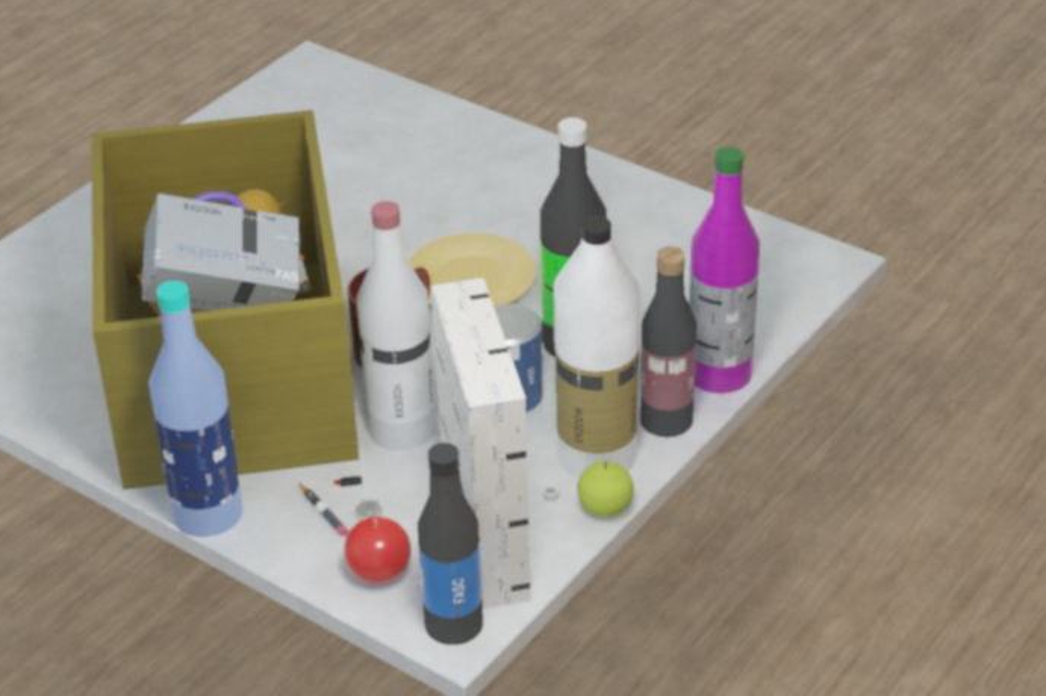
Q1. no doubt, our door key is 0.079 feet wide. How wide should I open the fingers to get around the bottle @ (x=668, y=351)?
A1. Approximately 0.2 feet.

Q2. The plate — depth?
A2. I'd say 8.5 feet.

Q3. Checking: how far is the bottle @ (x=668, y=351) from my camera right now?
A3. About 7.3 feet from the camera.

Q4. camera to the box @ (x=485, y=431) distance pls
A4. 6.5 feet.

